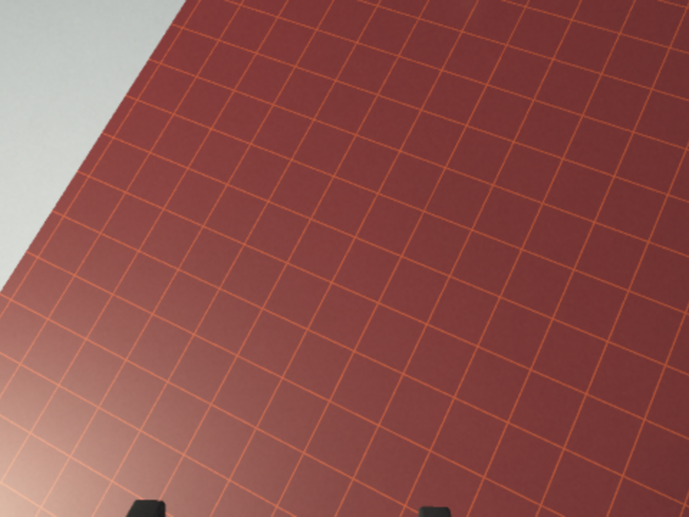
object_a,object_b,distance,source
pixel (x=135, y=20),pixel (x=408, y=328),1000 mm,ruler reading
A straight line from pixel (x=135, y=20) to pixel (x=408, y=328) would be 1000 mm long.
